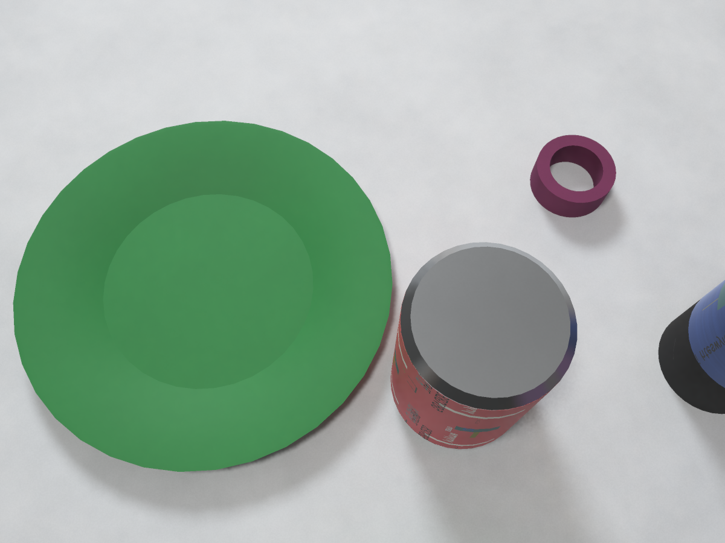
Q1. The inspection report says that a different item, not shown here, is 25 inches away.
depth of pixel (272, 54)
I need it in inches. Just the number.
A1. 18.9

